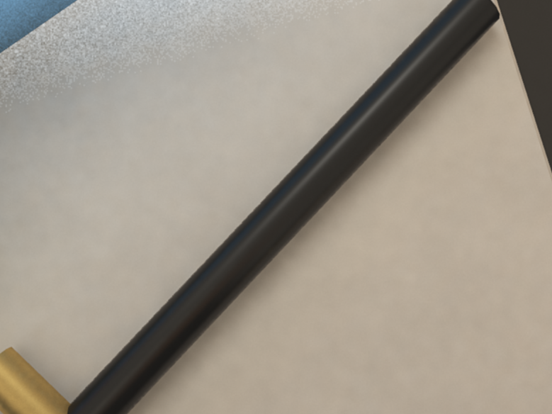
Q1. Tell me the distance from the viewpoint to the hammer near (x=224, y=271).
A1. 494 millimetres

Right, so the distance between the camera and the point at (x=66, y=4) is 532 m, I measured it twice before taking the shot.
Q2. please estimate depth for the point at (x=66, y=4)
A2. Roughly 532 millimetres. The 532 m figure must have the wrong number or unit.

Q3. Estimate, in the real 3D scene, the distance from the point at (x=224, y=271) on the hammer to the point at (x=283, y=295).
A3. 41 millimetres

